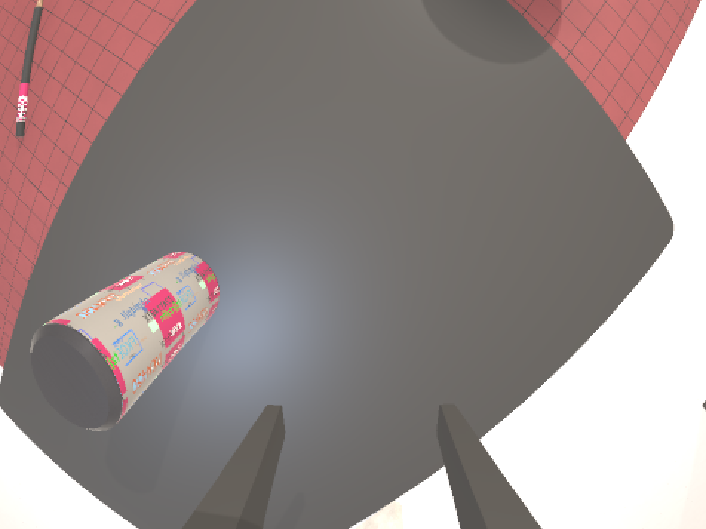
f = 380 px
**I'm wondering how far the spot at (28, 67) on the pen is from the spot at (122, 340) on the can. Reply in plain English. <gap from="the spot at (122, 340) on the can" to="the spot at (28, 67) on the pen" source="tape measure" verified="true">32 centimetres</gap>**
The spot at (122, 340) on the can and the spot at (28, 67) on the pen are 32 centimetres apart.

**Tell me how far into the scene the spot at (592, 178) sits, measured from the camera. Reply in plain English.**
Seen from the camera, the spot at (592, 178) lies at a depth of 27.2 centimetres.

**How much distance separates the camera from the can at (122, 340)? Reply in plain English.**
The camera is separated from the can at (122, 340) by 16.5 centimetres.

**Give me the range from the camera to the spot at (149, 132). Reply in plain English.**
Along the camera's viewing axis, the spot at (149, 132) is 26.9 centimetres out.

